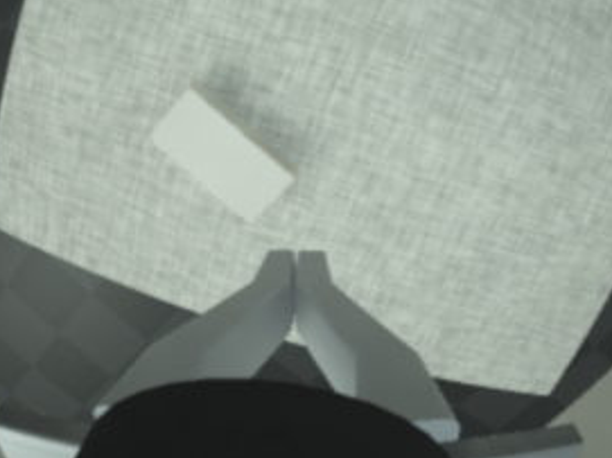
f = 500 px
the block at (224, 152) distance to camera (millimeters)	222
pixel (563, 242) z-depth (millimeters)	257
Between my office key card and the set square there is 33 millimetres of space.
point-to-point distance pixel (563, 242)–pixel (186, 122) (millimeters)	210
